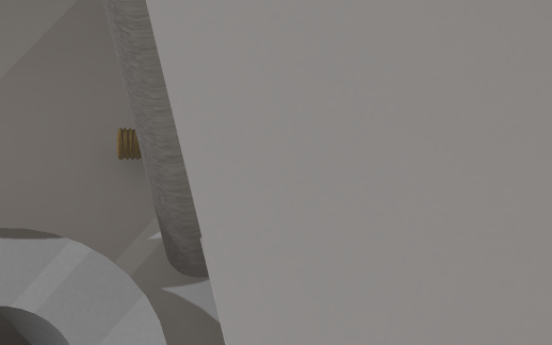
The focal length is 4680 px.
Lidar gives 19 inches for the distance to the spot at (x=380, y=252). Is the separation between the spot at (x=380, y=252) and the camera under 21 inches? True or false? True.
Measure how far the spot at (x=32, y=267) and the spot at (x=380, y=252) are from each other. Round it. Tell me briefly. The straight-line distance between the spot at (x=32, y=267) and the spot at (x=380, y=252) is 13 inches.
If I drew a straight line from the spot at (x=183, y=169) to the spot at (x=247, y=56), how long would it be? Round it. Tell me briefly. Taking depth into account, the spot at (x=183, y=169) and the spot at (x=247, y=56) are 12 inches apart.
